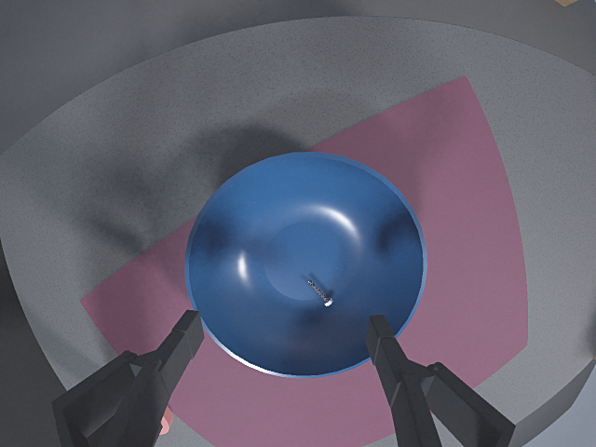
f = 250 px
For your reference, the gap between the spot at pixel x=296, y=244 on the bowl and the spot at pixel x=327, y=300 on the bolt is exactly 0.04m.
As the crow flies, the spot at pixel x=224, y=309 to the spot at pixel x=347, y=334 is 0.076m.
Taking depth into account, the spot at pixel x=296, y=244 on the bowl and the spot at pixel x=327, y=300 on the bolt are 0.04m apart.
